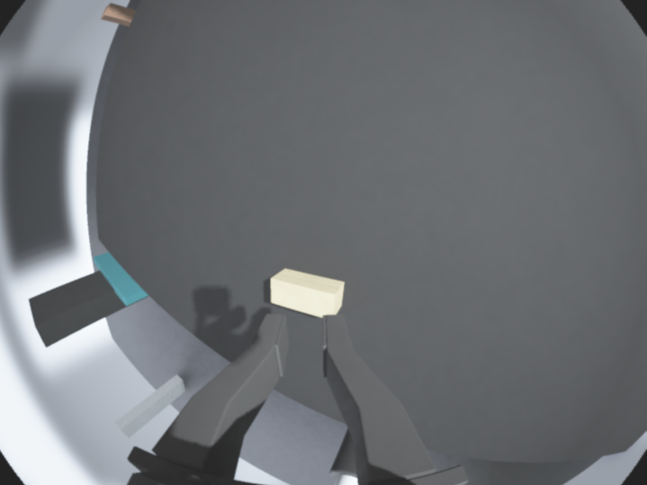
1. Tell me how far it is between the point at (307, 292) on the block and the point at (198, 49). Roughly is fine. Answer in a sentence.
The 3D distance between the point at (307, 292) on the block and the point at (198, 49) comes to 36 cm.
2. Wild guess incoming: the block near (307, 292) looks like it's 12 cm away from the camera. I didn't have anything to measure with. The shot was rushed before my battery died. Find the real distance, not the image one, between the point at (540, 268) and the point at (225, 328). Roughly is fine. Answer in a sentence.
Measured point to point, the point at (540, 268) and the point at (225, 328) are 40 cm apart.
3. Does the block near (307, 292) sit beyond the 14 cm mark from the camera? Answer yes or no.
Yes.
